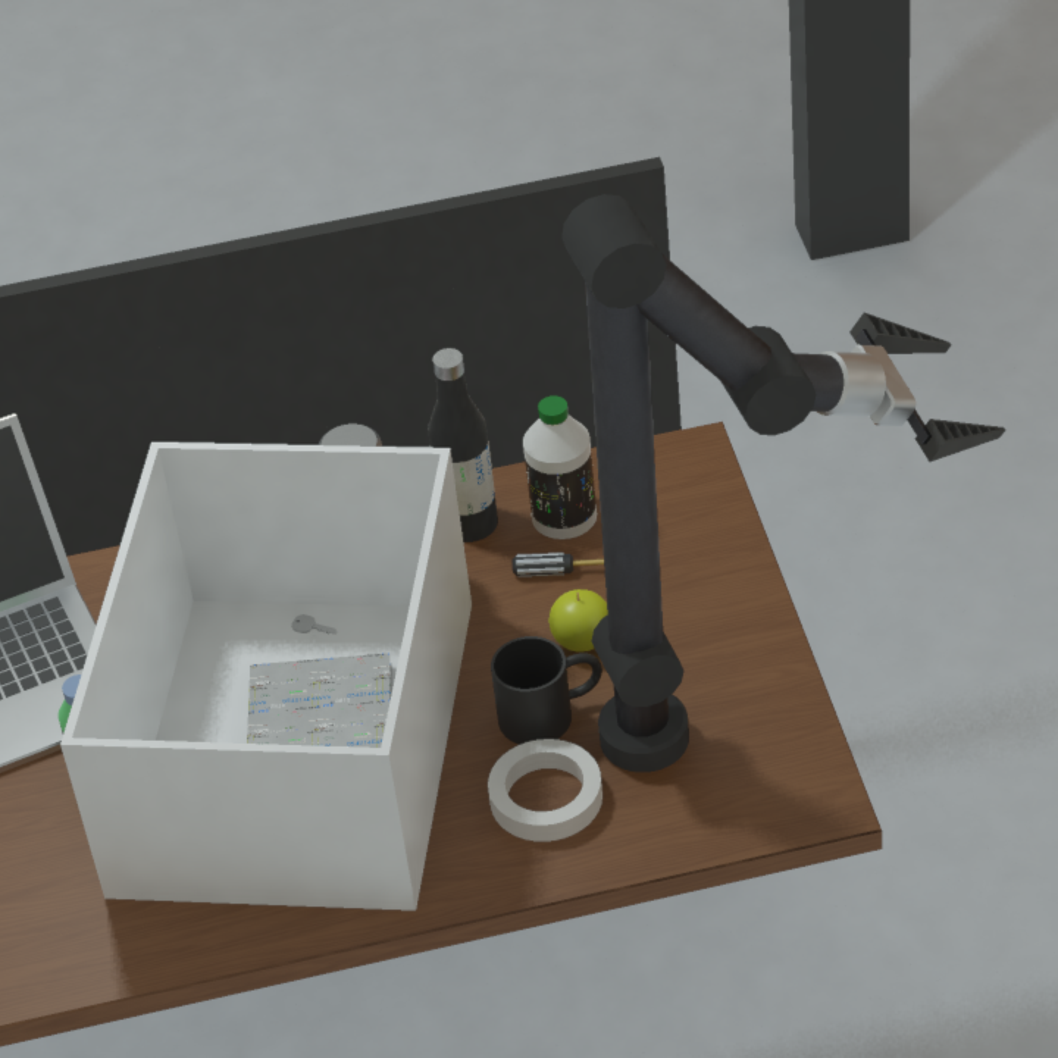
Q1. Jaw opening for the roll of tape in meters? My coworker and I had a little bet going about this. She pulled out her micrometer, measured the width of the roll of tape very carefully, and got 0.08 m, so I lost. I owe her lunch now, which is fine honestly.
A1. The stated value is 0.08 m.

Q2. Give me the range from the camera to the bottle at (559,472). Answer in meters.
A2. 2.36 m from the camera.

